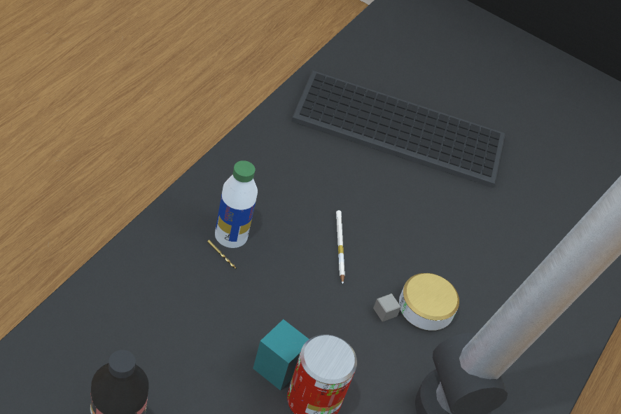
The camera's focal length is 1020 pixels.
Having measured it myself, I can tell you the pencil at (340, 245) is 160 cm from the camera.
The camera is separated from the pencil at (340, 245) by 160 cm.
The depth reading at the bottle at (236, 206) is 149.4 cm.
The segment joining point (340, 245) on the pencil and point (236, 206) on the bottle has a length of 19.7 cm.
